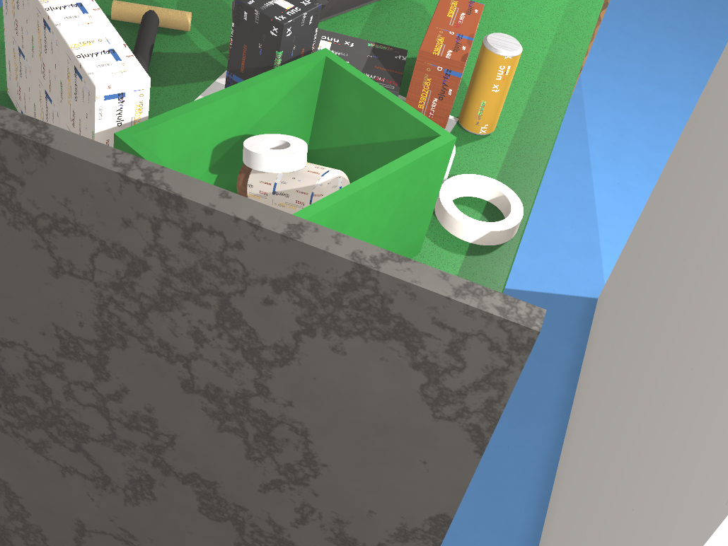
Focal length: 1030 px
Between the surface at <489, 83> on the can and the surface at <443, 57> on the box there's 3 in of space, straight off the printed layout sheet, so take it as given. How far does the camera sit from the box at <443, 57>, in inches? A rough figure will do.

Roughly 57 in

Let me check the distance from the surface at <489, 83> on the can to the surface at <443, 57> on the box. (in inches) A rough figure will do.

3 in

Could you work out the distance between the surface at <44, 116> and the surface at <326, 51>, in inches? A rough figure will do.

Roughly 14 in

